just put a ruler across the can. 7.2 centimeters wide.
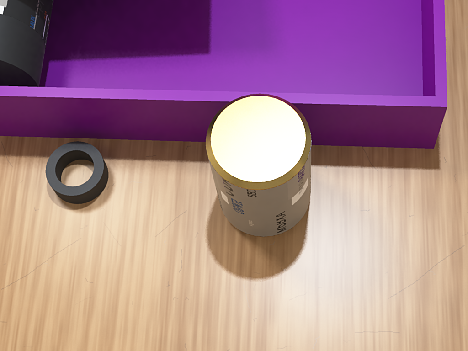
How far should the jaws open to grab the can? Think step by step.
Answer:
Real size = 7.2 cm (from the question)
Answer: 7.2 cm
